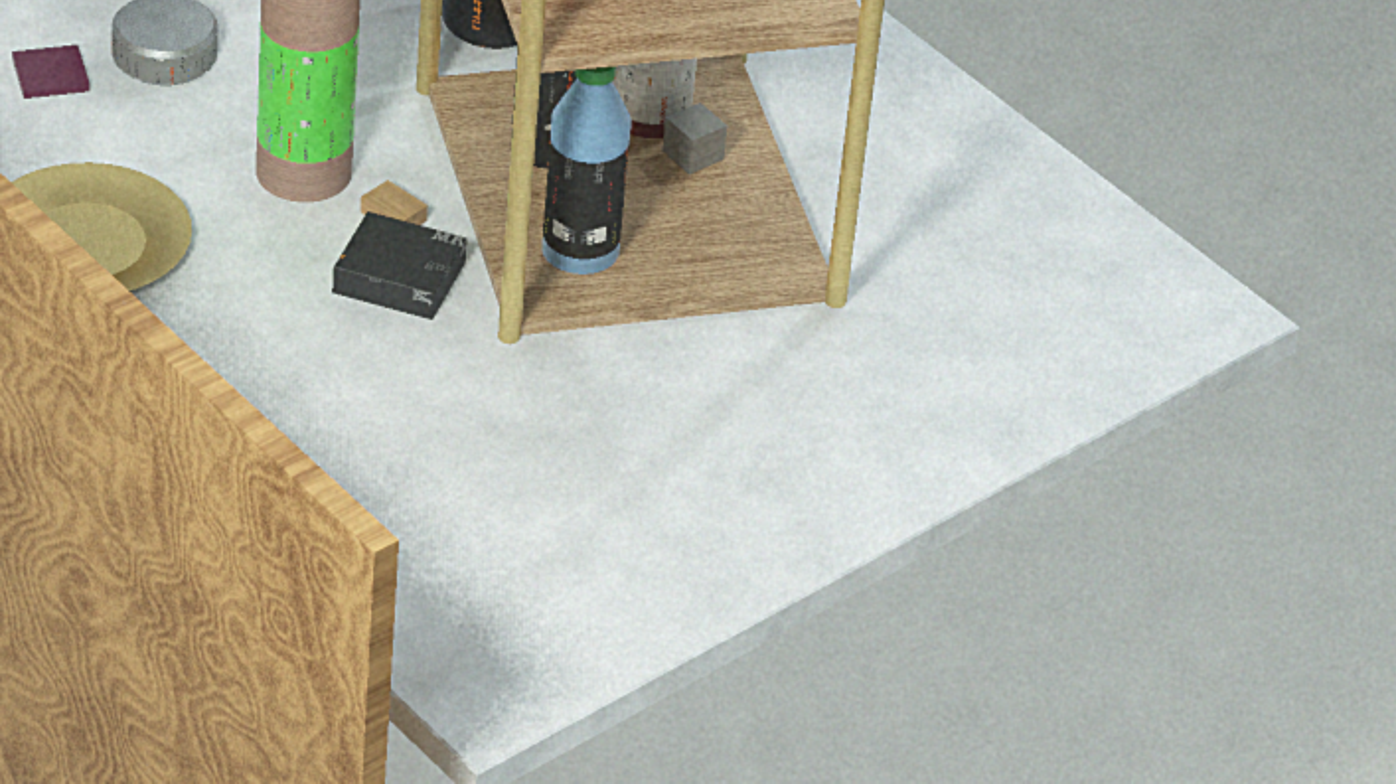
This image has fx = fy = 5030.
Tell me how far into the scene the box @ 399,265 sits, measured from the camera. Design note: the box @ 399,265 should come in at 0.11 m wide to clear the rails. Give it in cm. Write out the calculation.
Actual span ≈ 8.8 cm
Edges: (344, 250), (453, 280)
Span in the image = √((453 − 344)² + (280 − 250)²) = 113 px
Distance from the camera = focal length × actual span / span in the image = 5030 × 8.8 / 113 = 391.7 cm
